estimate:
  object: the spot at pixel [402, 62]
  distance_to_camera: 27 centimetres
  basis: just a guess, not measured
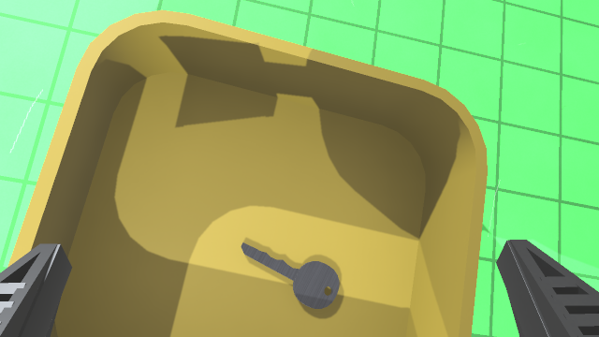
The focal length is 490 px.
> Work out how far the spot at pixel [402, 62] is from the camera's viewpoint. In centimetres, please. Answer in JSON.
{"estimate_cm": 24.8}
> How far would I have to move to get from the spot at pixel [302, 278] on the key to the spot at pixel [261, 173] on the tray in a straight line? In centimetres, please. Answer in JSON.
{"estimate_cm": 4.9}
